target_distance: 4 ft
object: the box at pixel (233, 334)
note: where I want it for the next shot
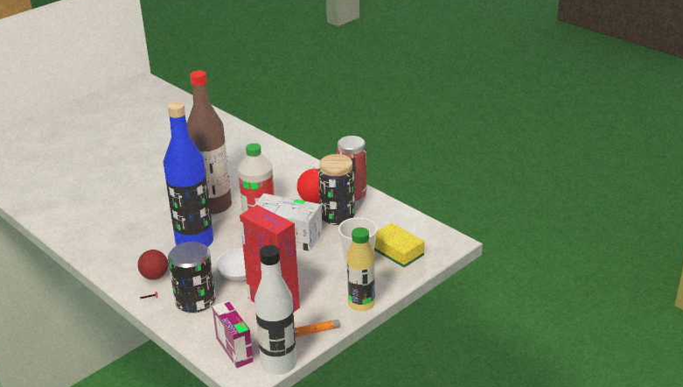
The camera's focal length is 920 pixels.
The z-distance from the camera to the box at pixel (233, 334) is 4.9 ft.
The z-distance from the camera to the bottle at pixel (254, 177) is 6 ft.
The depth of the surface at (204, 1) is 17.5 ft.
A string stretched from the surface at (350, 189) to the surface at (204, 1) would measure 12.3 ft.
